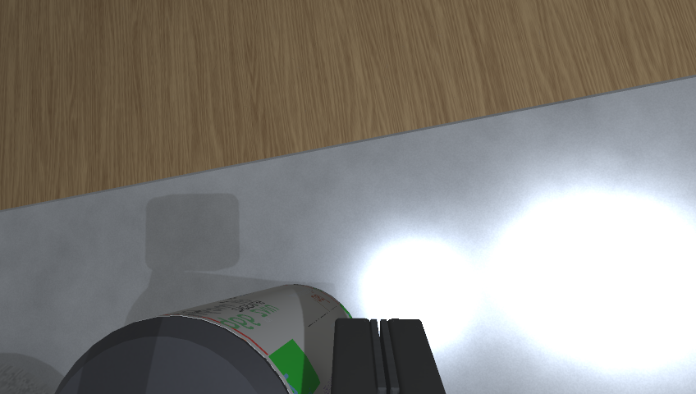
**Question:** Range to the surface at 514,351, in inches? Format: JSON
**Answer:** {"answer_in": 6.9}

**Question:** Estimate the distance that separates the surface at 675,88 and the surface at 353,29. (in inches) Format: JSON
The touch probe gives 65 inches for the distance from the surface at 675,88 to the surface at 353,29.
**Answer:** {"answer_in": 65}

